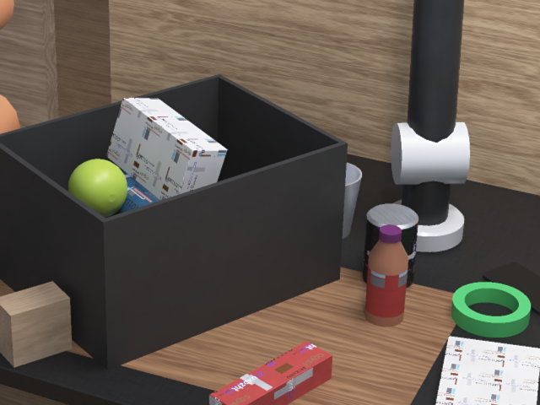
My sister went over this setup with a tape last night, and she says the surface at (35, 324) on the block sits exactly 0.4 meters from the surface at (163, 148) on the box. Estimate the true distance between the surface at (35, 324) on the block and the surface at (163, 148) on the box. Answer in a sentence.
I get 0.4 meters.
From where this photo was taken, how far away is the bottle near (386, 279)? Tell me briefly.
2.7 meters from the camera.
